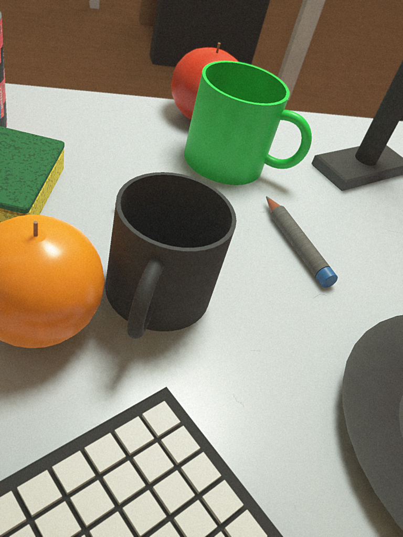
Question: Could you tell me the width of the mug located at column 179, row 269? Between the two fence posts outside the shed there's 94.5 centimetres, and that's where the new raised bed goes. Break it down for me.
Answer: Depth: about 34.4 cm
Edges: (110, 250), (222, 264)
Span in pixels = sqrt((222 - 110)^2 + (264 - 250)^2) = 113 px
Focal length: about 510 px
Physical span = depth * span in pixels / focal length = 34.4 * 113 / 510 = 7.6 cm
